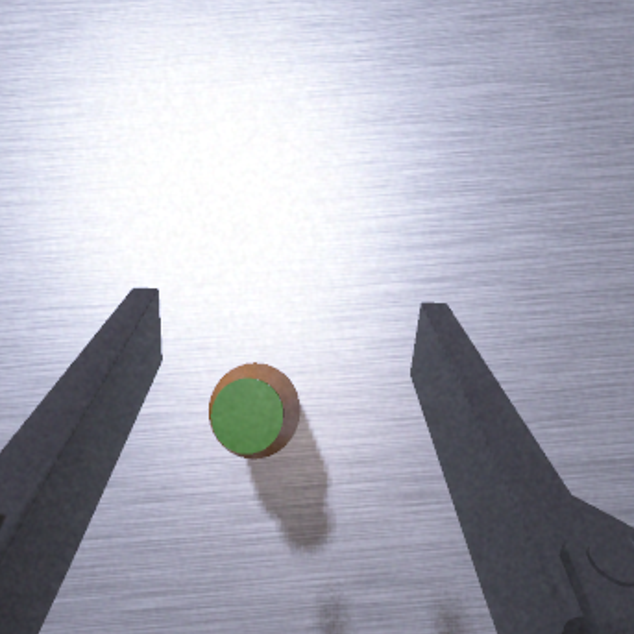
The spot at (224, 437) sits 218 mm from the camera.
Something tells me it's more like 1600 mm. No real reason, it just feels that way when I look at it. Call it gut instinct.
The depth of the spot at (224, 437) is 218 mm.
